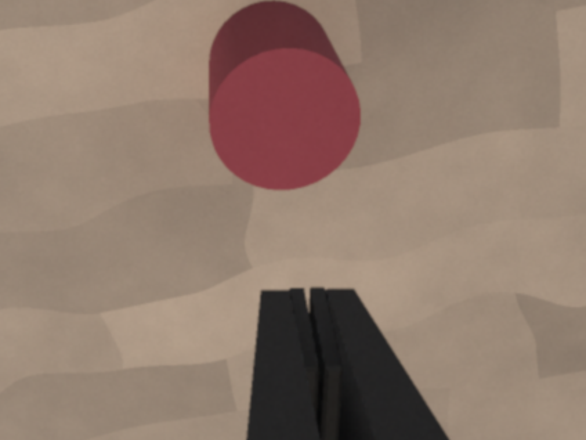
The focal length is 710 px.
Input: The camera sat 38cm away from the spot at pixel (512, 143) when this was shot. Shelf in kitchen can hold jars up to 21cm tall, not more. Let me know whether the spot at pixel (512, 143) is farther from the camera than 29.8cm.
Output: yes
